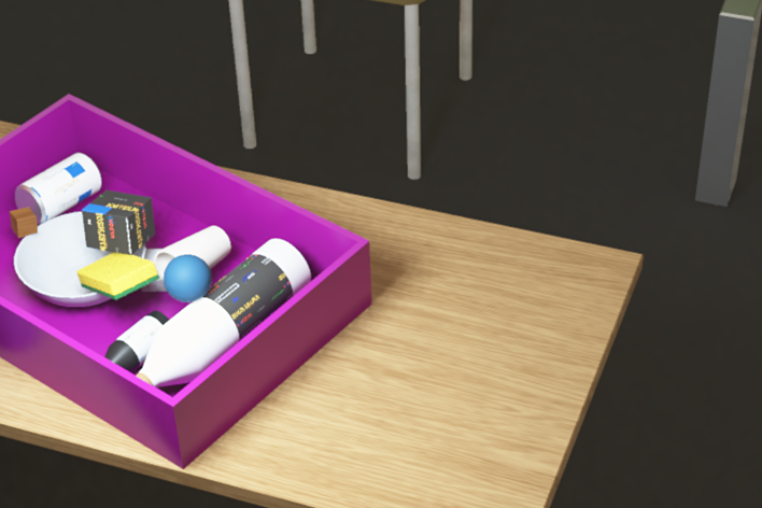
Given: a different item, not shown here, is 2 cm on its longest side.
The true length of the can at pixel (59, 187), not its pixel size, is 13 cm.
